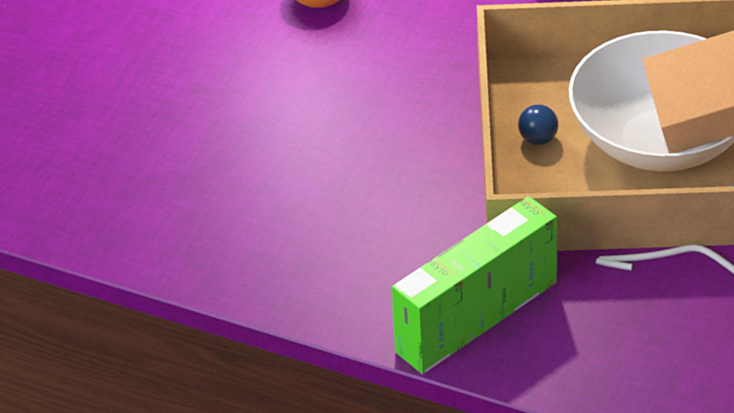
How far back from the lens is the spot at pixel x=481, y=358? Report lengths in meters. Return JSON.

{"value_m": 2.38}

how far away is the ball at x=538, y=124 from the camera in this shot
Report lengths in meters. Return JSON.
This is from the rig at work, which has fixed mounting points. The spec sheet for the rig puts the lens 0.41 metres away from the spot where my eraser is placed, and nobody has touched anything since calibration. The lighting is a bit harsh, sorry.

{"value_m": 2.56}

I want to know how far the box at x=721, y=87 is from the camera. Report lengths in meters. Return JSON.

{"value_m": 2.49}

